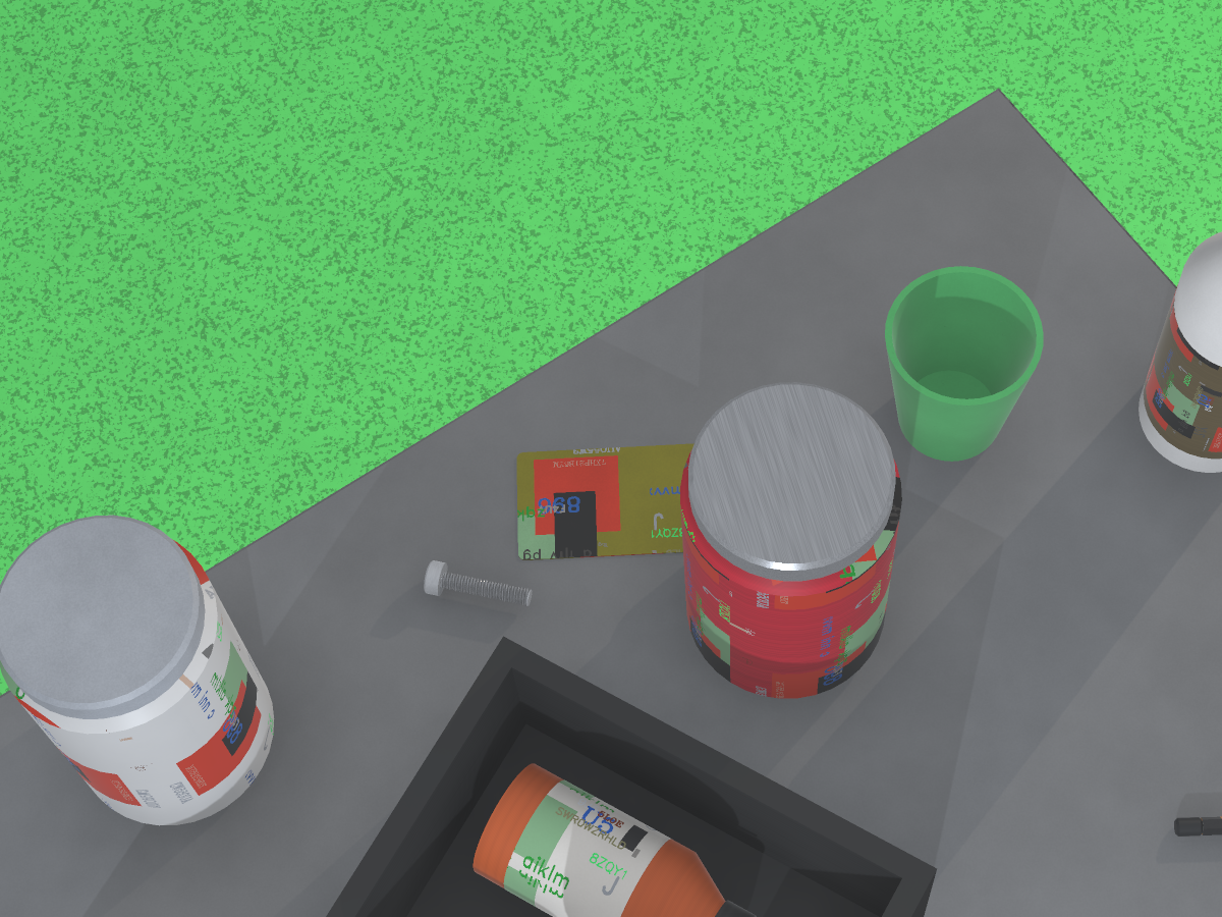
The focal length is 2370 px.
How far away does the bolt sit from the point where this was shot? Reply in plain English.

1062 millimeters or so.

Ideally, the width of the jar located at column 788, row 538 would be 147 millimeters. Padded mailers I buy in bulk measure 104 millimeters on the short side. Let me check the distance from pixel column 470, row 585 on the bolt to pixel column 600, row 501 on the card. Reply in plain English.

Close to 73 millimeters.

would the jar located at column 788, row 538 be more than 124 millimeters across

No

